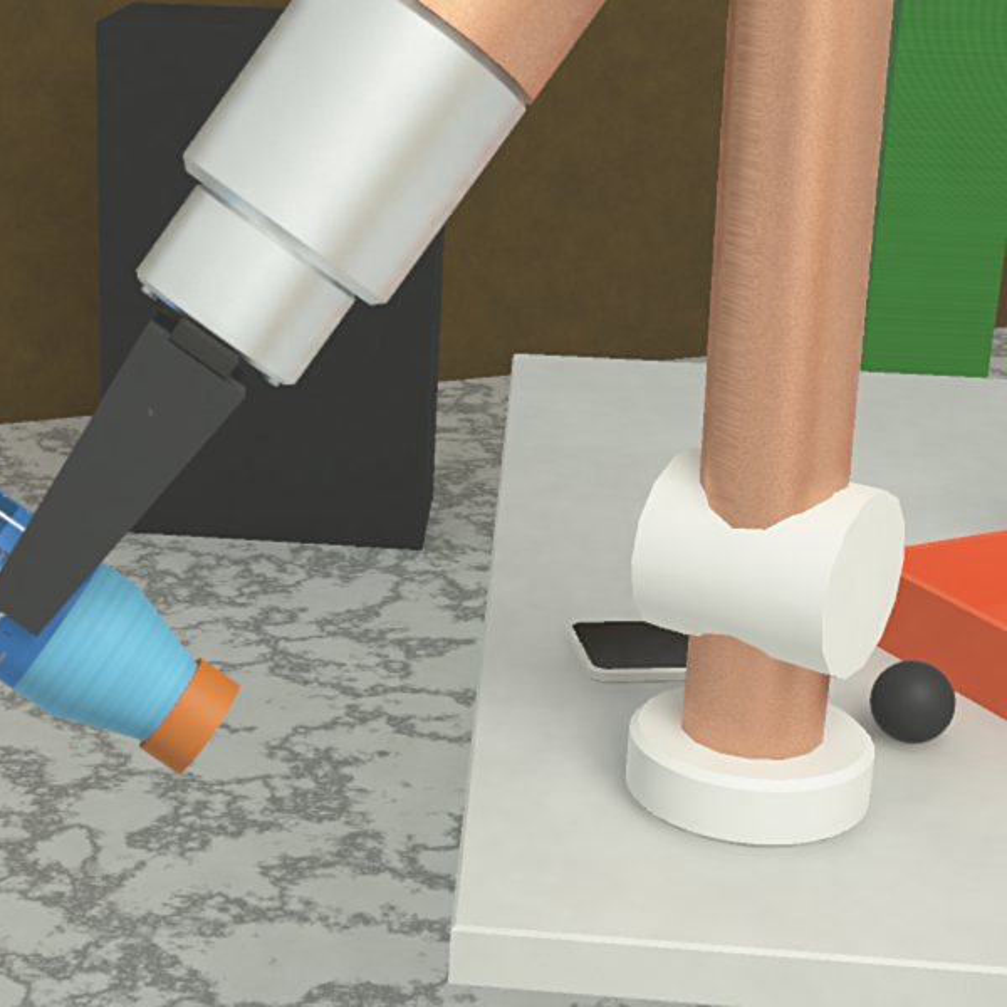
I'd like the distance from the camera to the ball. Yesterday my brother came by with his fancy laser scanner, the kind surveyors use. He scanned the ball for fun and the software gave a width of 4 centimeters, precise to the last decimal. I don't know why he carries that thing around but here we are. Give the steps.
True size ≈ 4.0 cm, as given
Edge pixels: (882, 671), (942, 732)
Apparent size = √((942 − 882)² + (732 − 671)²) = 86 px
Focal length ≈ 2090 px
Depth = focal length × true size ÷ apparent size = 2090 × 4.0 ÷ 86 = 97.2 cm
